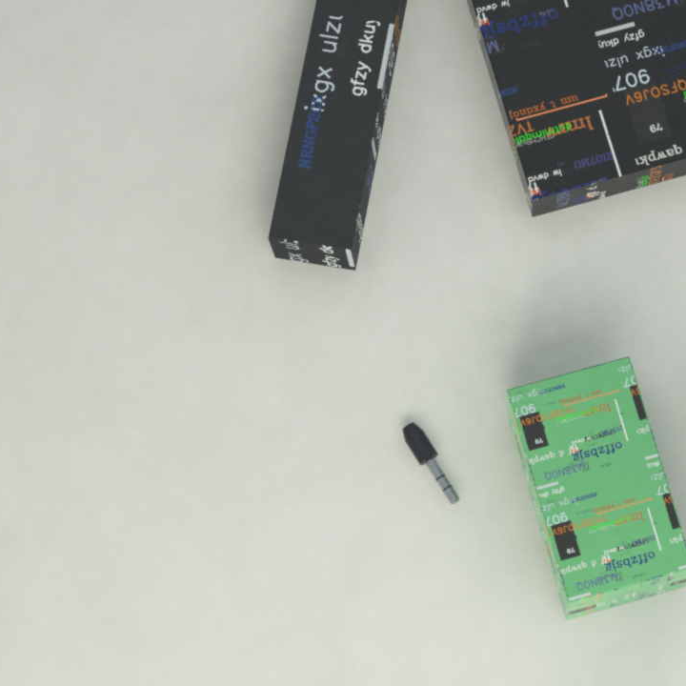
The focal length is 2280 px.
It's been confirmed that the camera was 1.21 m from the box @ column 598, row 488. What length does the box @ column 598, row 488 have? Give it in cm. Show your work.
Distance from the camera ≈ 121.0 cm (from the question)
Opposite edges: (566, 373), (632, 601)
Size in the image = √((632 - 566)² + (601 - 373)²) = 237 px
Physical size = distance from the camera × size in the image / focal length = 121.0 × 237 / 2280 = 12.6 cm
